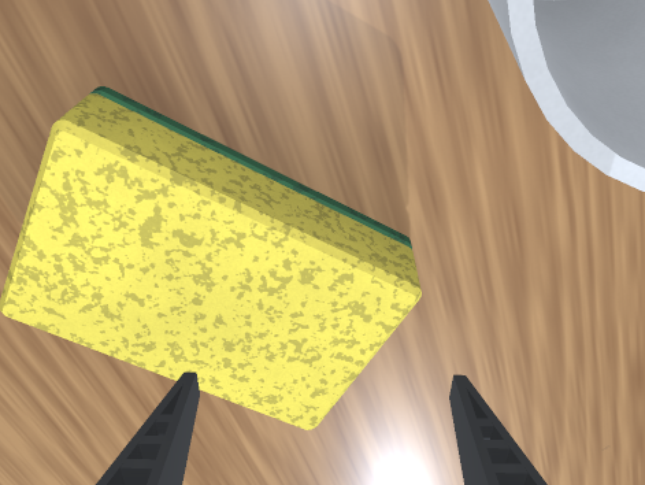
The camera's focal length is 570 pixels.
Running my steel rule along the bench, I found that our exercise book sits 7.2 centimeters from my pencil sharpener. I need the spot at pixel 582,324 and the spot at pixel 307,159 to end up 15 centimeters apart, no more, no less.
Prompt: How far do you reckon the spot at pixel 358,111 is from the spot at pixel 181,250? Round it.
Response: Looks like 7 centimeters.

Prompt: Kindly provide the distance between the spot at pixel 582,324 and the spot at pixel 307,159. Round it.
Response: Roughly 12 centimeters in a straight line.

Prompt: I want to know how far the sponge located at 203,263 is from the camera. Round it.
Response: Approximately 16 centimeters.

